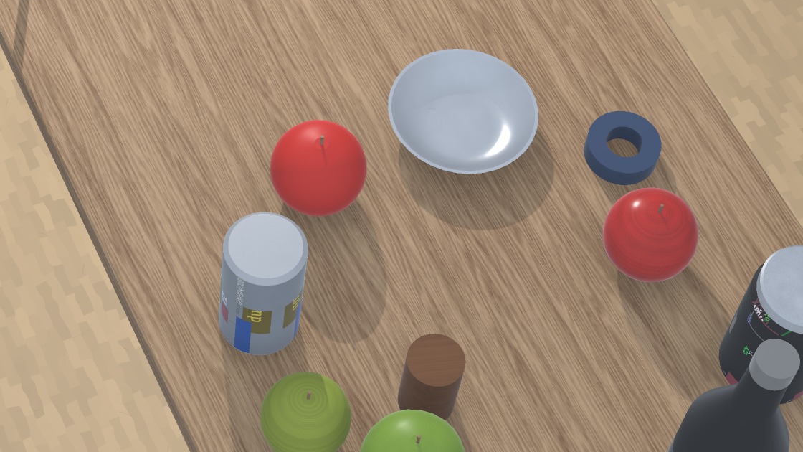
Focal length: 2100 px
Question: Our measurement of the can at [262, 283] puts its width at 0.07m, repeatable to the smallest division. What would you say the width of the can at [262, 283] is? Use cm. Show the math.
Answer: True size = 7.0 cm (as stated)
There's nothing to calculate: the width is 7.0 cm.
